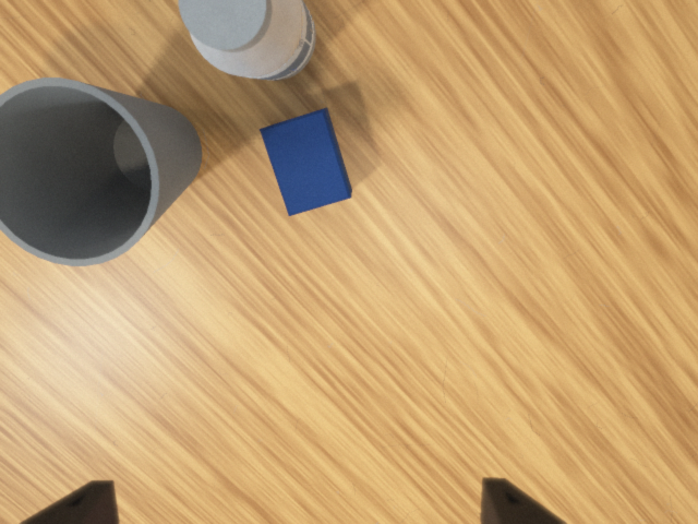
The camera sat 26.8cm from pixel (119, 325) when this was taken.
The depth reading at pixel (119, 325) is 26.8cm.
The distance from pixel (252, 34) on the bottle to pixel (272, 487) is 22.7cm.
